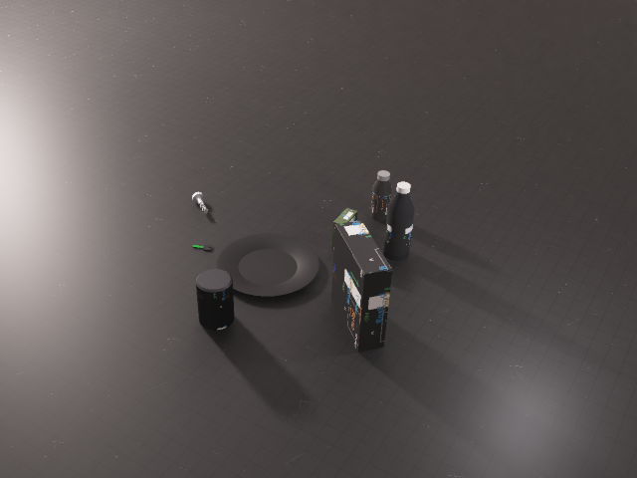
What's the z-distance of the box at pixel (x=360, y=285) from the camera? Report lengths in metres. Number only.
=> 1.45
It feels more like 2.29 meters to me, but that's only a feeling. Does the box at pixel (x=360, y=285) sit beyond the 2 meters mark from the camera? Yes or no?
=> No
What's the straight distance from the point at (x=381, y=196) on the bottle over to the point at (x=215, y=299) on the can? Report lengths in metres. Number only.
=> 0.55
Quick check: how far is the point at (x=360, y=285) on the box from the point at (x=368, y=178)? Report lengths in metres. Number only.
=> 0.68
